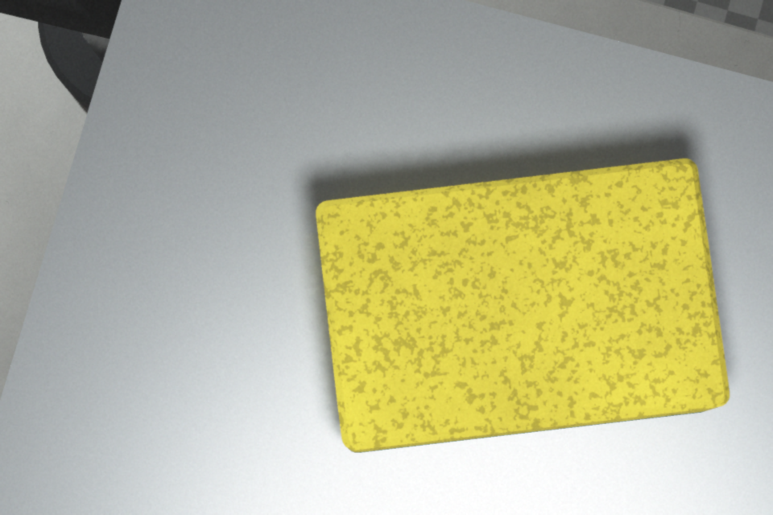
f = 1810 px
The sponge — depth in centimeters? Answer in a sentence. Along the camera's viewing axis, the sponge is 50.8 cm out.
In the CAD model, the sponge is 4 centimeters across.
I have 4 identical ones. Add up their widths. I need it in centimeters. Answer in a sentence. That comes to 16 cm.
